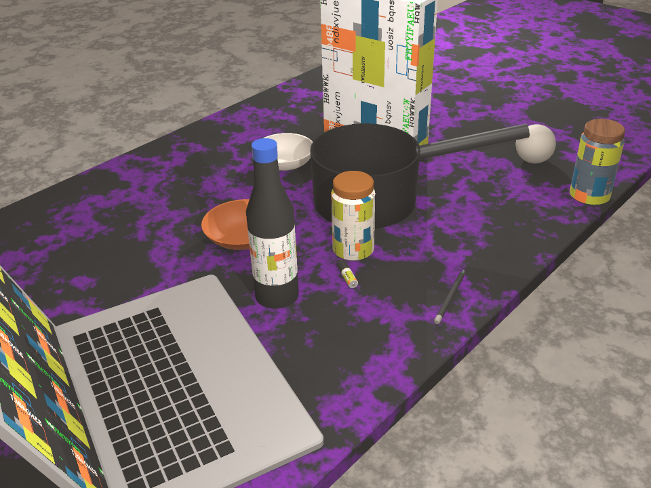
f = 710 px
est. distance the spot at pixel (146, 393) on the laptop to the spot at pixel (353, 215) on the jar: 35.9 cm.
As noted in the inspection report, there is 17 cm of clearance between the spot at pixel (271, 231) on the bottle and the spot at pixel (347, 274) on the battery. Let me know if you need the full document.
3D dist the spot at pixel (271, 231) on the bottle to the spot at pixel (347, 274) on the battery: 17 cm.
